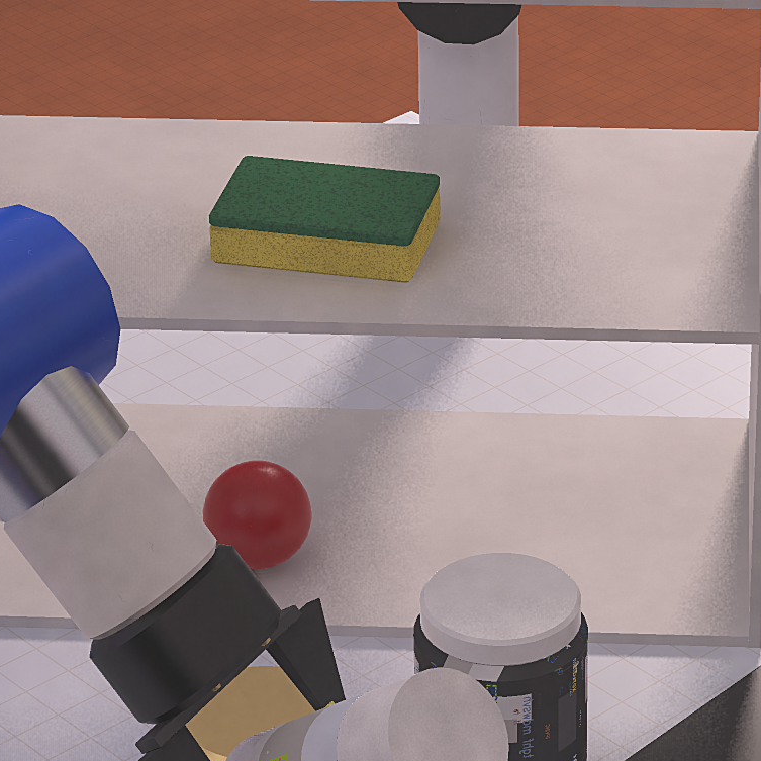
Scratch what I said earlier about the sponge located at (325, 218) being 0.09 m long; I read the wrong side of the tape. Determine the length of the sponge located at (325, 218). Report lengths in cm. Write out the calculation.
Depth ≈ 192.0 cm
Opposite edges: (213, 207), (434, 229)
Size in pixels = √((434 - 213)² + (229 - 207)²) = 222 px
Focal length ≈ 3840 px
True size = depth · size in pixels / focal length = 192.0 · 222 / 3840 = 11.1 cm
